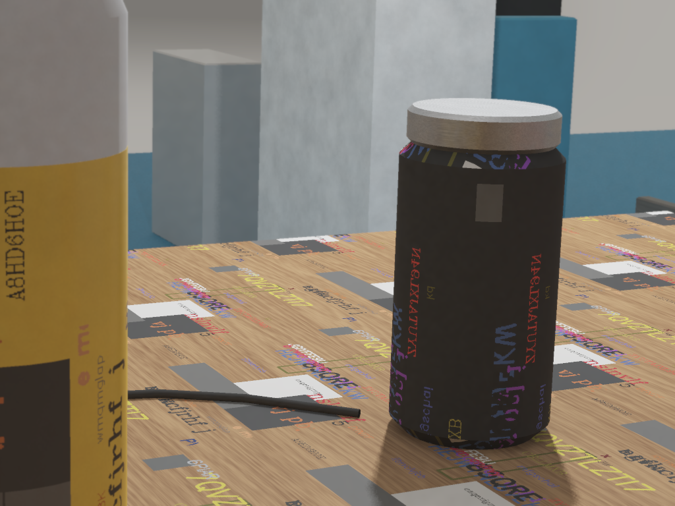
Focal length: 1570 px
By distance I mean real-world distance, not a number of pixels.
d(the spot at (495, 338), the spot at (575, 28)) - 91.3 inches
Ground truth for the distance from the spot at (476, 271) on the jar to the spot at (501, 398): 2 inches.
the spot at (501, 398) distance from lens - 23.4 inches
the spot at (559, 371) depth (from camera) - 28 inches
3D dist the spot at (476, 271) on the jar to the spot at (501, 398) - 2 inches
